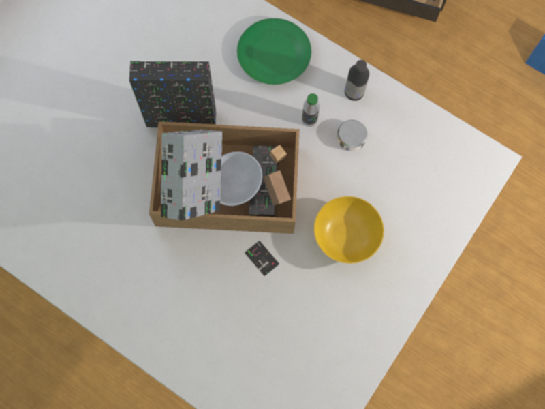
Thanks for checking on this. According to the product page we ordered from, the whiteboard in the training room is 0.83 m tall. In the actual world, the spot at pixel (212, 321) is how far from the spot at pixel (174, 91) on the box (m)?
0.61 m
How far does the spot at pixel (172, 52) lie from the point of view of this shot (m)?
The spot at pixel (172, 52) sits about 2.21 m away.
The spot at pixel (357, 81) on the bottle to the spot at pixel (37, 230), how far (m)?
I'd say 0.97 m.
